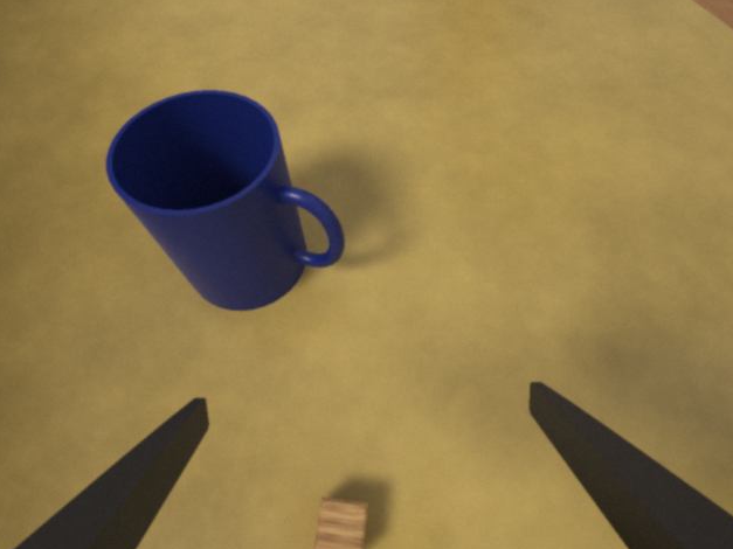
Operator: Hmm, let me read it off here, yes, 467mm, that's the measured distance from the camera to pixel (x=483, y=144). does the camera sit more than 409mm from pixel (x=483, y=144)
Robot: yes
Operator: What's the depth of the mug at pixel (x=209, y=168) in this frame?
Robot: ~358mm
